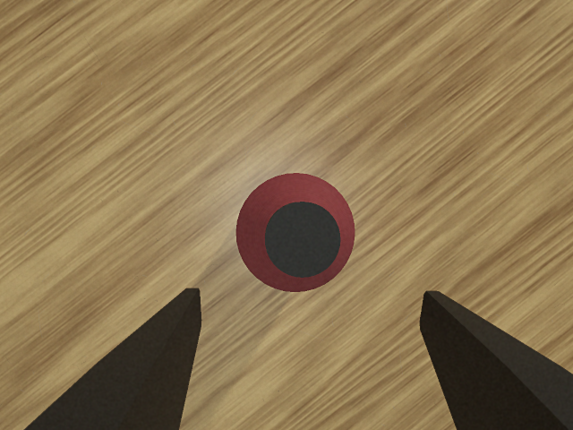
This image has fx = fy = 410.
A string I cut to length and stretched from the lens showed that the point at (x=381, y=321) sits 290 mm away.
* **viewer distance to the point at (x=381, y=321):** 290 mm
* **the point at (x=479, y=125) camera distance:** 289 mm
